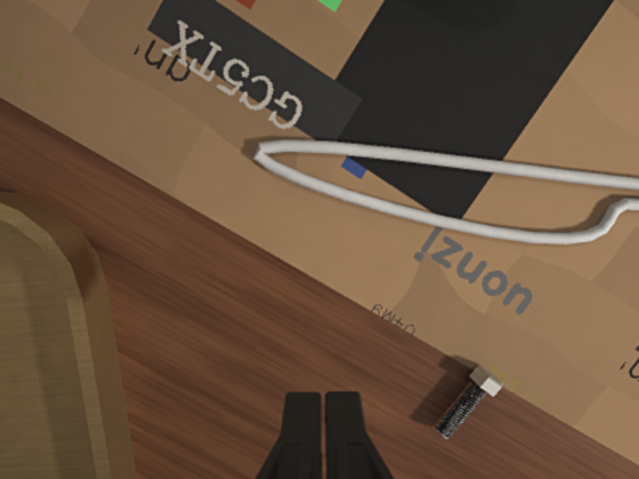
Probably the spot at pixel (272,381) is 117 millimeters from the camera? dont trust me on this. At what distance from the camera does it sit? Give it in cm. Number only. 15.9
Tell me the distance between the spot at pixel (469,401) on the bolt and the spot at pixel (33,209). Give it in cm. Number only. 14.8
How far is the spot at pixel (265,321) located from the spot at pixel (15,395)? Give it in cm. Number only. 8.8
